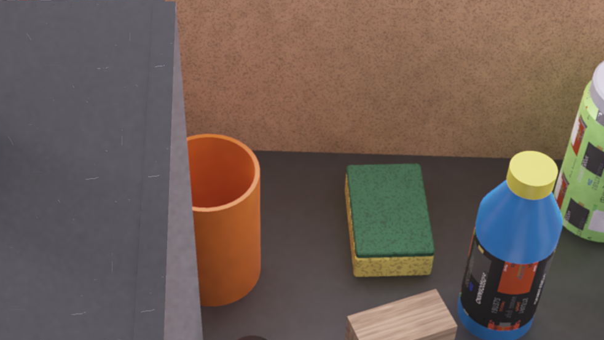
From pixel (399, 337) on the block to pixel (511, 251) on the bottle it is 3.8 inches.
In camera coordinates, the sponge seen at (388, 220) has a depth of 32 inches.
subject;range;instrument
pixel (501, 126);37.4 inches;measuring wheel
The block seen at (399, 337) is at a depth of 31.1 inches.
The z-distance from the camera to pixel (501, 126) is 37.4 inches.
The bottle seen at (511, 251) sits 30 inches from the camera.
